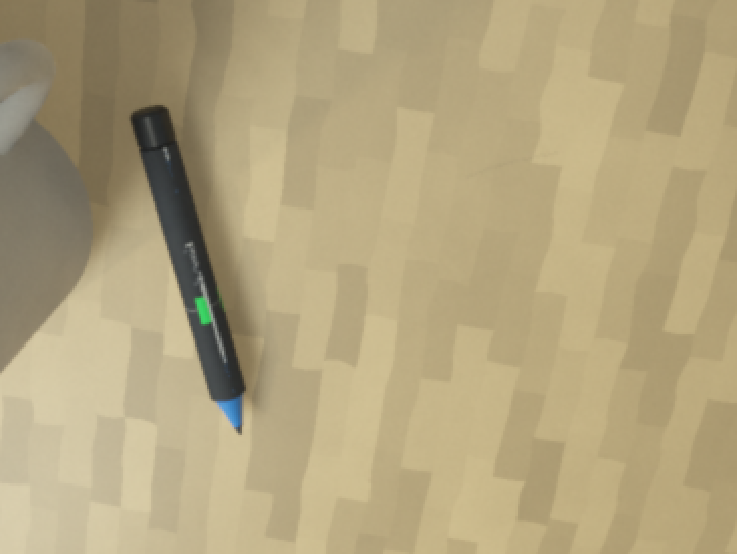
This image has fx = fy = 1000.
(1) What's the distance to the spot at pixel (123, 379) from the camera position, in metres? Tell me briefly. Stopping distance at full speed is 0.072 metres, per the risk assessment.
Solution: 0.302 metres, roughly.
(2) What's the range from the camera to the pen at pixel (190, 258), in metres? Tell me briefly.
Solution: Its depth is about 0.273 metres.
